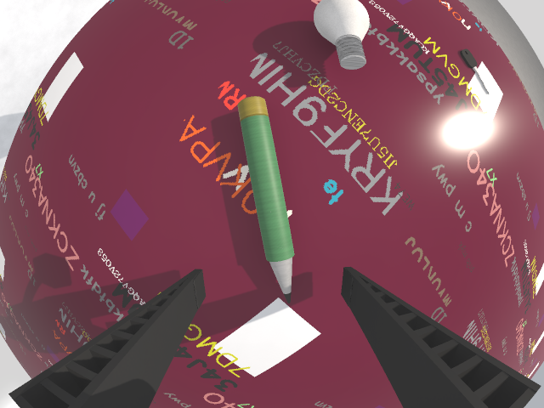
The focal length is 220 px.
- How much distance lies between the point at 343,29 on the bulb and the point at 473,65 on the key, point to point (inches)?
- Approximately 6.3 inches
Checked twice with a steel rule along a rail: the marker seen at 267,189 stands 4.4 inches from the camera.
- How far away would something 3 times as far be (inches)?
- 13.2 inches
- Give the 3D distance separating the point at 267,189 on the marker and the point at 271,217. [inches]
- Approximately 0.6 inches
